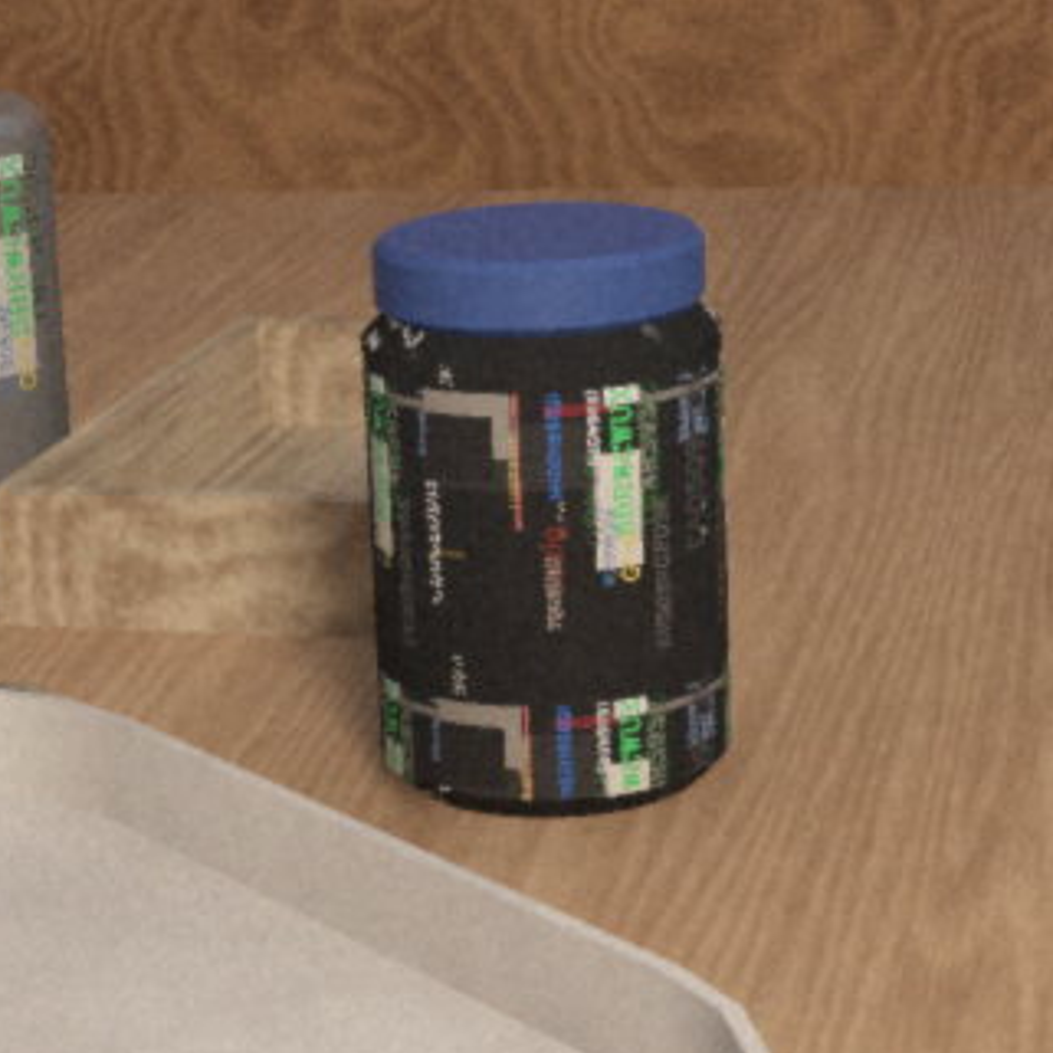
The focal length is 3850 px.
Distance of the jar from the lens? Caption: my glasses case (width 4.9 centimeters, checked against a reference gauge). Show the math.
Actual span ≈ 7.1 cm
Opposite edges: (372, 514), (723, 506)
Apparent span = √((723 - 372)² + (514 - 506)²) = 351 px
Depth = focal length · actual span / apparent span = 3850 · 7.1 / 351 = 77.9 cm
